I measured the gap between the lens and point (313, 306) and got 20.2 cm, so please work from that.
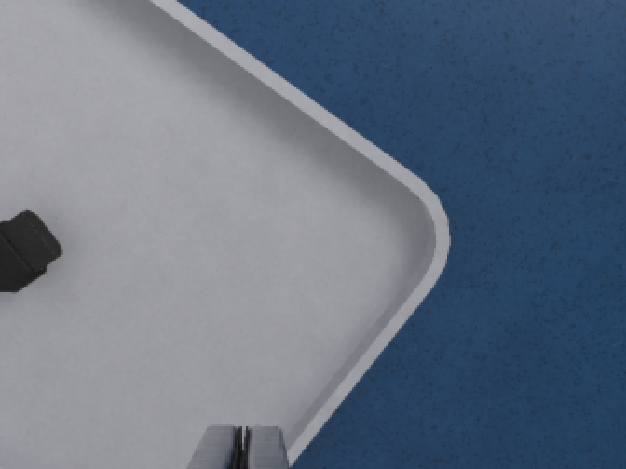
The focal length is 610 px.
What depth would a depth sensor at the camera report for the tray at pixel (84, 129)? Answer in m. 0.189m
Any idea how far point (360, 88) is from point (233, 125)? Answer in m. 0.041m
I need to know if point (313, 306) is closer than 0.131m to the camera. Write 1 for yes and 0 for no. 0
